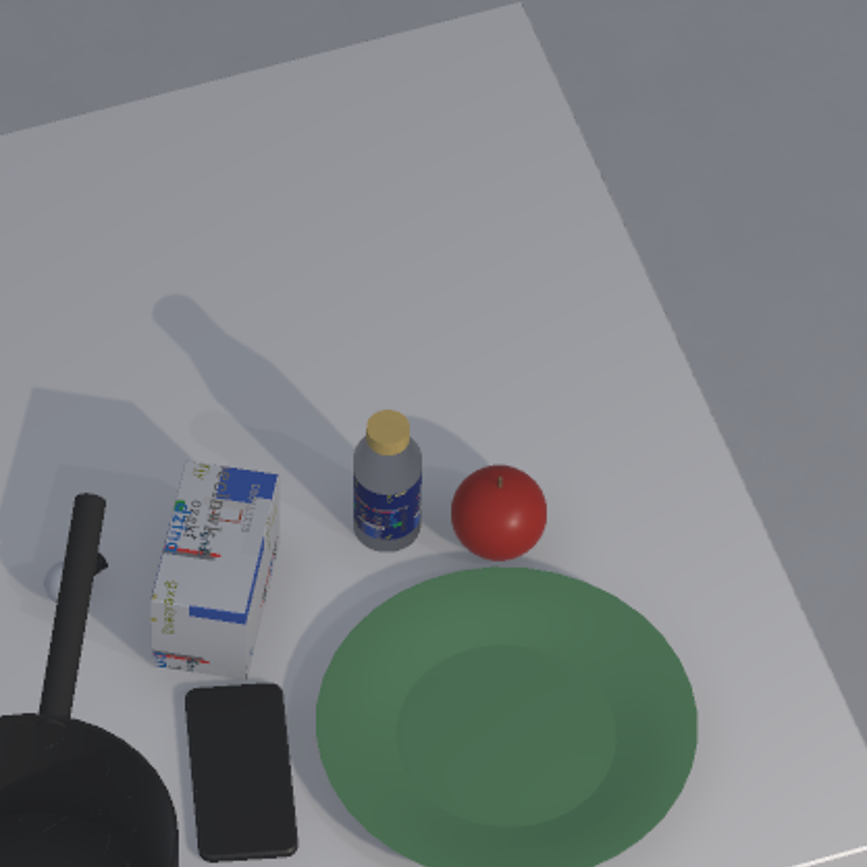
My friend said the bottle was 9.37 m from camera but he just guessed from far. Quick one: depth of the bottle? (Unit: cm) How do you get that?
Actual size ~ 4.6 cm
Edge pixels: (354, 481), (421, 481)
Size in the image = 421 - 354 = 67 px
Focal length ~ 6290 px
Depth = focal length * actual size / size in the image = 6290 * 4.6 / 67 = 431.9 cm
